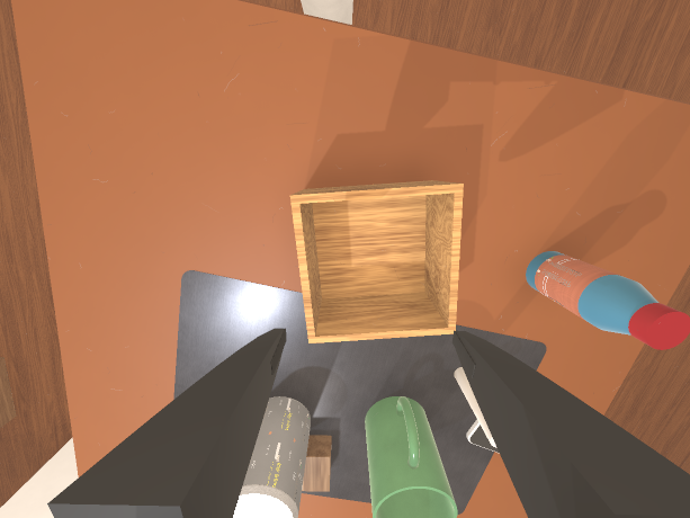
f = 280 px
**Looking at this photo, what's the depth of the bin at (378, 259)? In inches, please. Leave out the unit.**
12

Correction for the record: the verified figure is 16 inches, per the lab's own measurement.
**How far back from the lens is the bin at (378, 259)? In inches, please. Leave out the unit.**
16

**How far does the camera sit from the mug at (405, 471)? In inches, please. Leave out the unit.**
14

